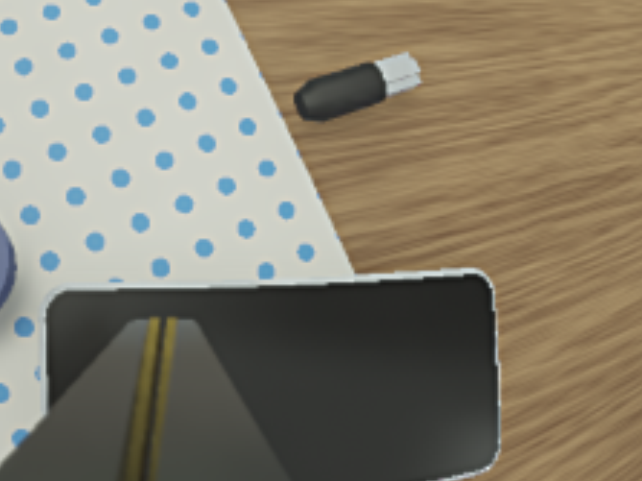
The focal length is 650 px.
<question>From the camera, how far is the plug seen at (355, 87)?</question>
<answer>20.3 centimetres.</answer>
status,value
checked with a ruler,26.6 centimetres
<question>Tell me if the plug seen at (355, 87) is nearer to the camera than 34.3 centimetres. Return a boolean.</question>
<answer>True</answer>
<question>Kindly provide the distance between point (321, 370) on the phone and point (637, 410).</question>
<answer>20.1 centimetres.</answer>
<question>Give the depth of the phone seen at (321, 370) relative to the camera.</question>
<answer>24.8 centimetres.</answer>
